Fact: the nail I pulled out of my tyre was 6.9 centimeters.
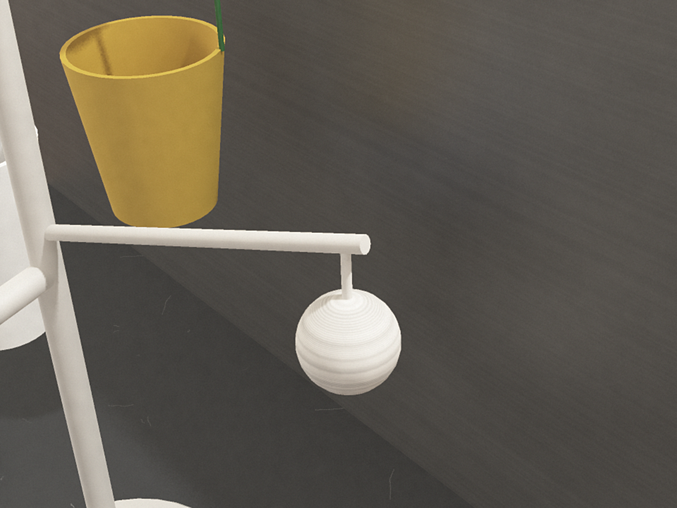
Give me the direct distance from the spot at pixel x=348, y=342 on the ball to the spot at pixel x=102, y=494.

That's roughly 23 centimeters.

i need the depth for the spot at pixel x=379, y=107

57 centimeters.

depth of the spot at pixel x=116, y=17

I'd say 77 centimeters.

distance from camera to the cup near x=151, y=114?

Maybe 53 centimeters.

